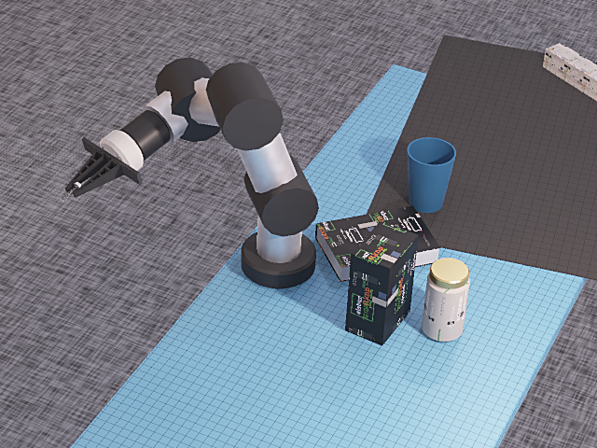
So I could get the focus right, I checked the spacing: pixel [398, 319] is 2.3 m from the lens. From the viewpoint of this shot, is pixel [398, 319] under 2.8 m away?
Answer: yes
